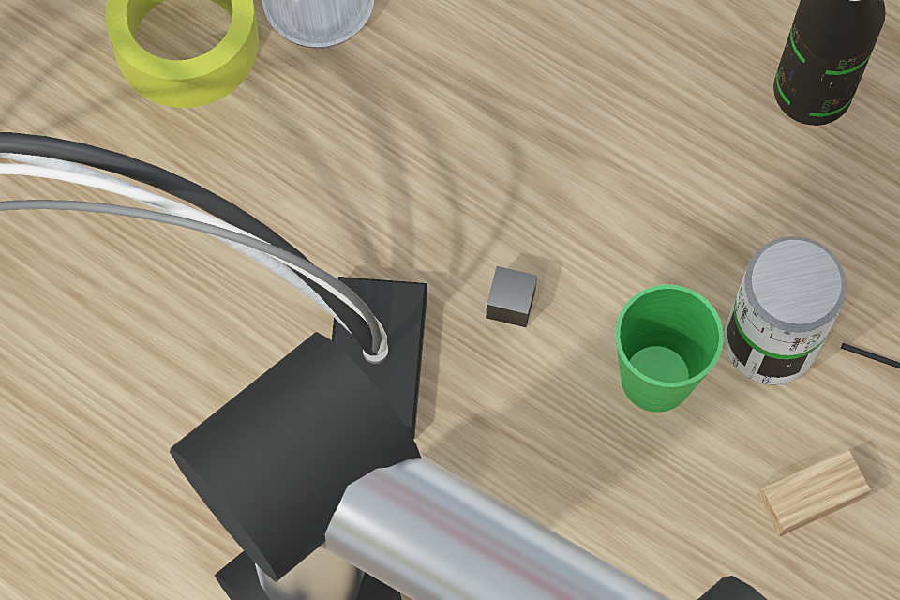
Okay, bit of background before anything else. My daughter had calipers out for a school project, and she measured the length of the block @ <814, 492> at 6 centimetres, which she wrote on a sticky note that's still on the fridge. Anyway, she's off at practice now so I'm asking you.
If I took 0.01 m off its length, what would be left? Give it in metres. 0.05 m
